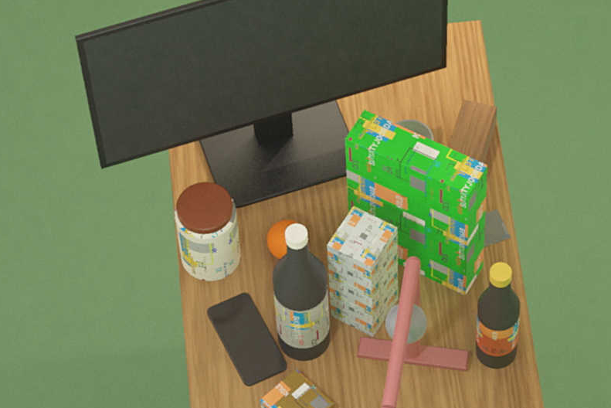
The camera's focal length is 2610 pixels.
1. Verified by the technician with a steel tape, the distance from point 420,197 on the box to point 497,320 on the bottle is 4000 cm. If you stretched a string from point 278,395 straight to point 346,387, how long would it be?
Approx. 10 cm.
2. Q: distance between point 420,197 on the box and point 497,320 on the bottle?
About 20 cm, going by the photo. Is 4000 cm a typo?
